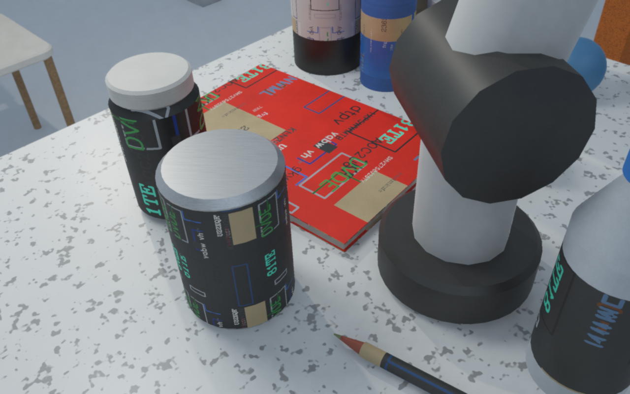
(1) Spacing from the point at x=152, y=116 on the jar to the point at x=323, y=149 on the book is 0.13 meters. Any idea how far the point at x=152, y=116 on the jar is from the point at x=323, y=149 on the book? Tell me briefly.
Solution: Straight line: 0.13 meters.
